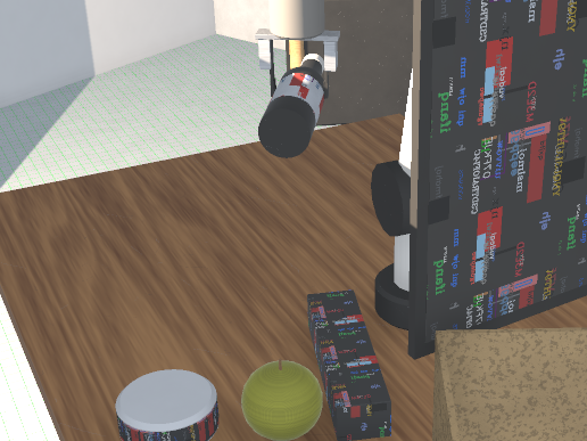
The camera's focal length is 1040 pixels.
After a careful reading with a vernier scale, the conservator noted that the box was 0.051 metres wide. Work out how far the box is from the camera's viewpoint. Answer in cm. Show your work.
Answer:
Actual span ≈ 5.1 cm (your figure)
Endpoints: (320, 372), (375, 358)
Apparent span = √((375 - 320)² + (372 - 358)²) = 57 px
Depth = focal length · actual span / apparent span = 1040 · 5.1 / 57 = 93.1 cm
